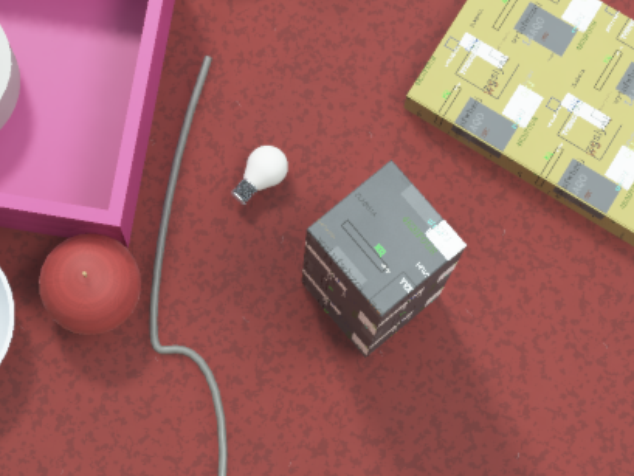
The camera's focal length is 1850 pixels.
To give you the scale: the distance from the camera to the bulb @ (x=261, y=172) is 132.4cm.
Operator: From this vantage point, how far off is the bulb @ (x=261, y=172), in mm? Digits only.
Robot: 1324
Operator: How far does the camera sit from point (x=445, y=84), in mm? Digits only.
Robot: 1333
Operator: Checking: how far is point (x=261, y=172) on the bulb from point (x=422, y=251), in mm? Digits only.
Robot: 215
